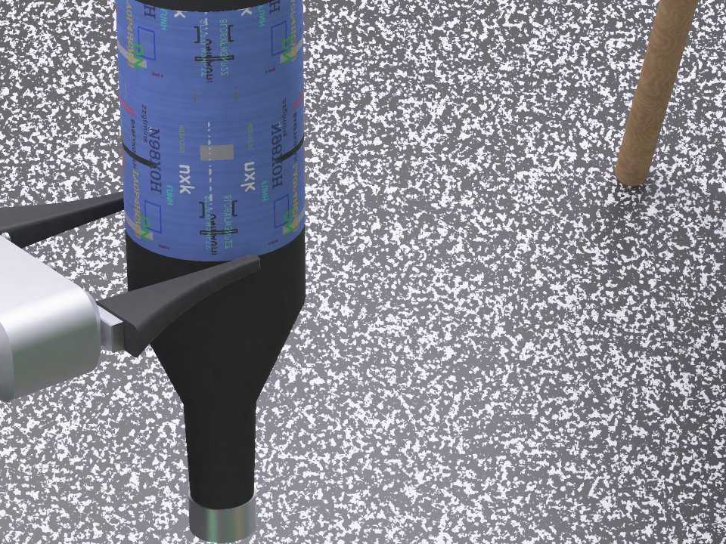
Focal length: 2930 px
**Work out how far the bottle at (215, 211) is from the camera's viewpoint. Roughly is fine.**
About 119 cm

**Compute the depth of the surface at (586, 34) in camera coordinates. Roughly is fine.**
About 253 cm

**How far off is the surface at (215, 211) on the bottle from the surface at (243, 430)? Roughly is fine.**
About 12 cm

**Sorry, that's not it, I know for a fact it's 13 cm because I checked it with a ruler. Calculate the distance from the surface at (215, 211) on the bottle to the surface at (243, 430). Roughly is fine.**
13 cm

